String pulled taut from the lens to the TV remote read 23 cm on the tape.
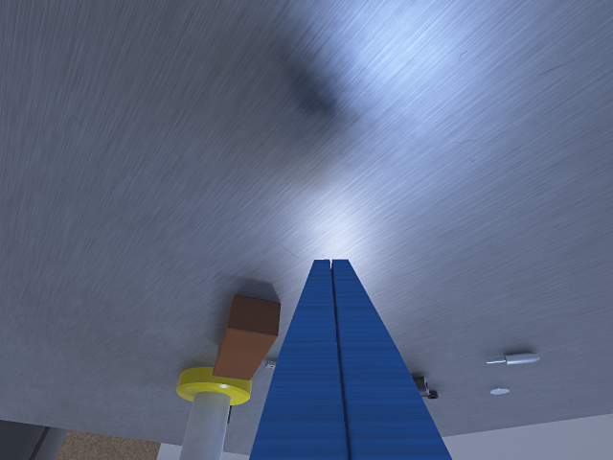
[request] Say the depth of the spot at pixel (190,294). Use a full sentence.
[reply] The spot at pixel (190,294) sits 24.4 cm from the camera.
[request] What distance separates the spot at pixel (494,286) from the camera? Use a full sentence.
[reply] Seen from the camera, the spot at pixel (494,286) lies at a depth of 22.4 cm.
